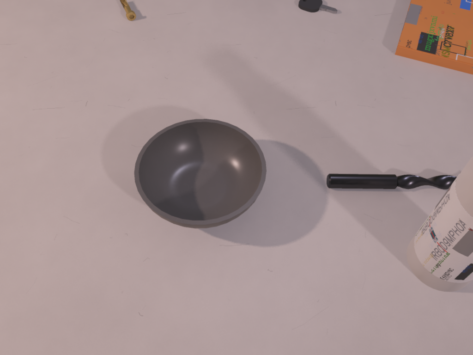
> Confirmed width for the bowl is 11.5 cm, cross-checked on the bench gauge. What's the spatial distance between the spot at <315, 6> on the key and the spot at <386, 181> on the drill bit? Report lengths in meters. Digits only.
0.294
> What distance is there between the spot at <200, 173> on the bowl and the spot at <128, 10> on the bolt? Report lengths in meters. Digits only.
0.276
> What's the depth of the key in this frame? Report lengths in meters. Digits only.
0.592
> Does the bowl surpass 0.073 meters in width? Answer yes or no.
yes
